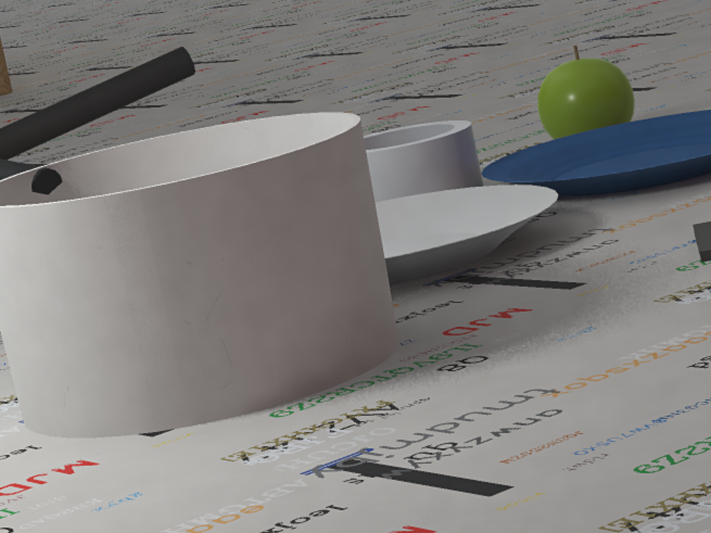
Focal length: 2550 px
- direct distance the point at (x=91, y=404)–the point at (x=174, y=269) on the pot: 8 centimeters.
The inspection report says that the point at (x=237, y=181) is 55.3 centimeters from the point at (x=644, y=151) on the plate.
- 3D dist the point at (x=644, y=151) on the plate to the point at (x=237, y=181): 55.3 centimeters.
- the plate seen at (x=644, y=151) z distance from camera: 162.6 centimeters.
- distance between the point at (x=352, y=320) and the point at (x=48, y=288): 13.9 centimeters.
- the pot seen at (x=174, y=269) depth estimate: 112.7 centimeters.
